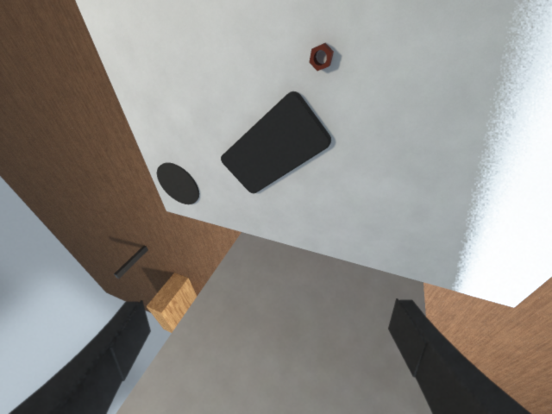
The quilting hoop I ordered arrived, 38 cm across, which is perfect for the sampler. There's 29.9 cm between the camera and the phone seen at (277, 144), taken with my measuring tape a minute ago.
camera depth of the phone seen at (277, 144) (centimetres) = 29.9
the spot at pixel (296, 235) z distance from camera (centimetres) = 40.2
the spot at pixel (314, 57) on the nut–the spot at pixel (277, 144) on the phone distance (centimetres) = 10.2
